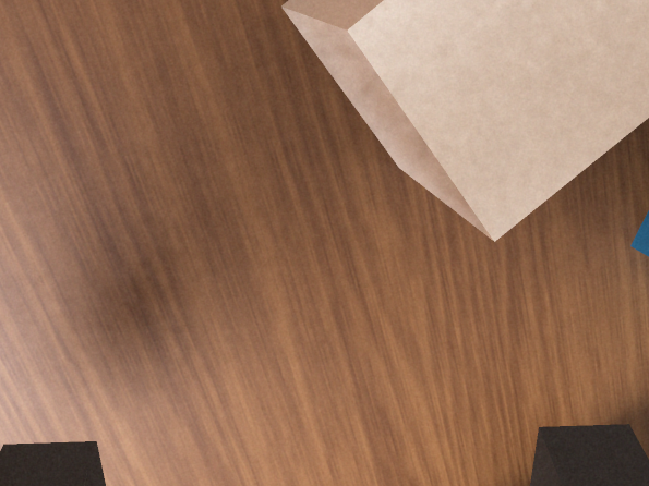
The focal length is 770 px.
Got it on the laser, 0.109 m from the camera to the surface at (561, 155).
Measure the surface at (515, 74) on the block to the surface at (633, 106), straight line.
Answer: 0.02 m
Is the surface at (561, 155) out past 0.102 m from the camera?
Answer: yep
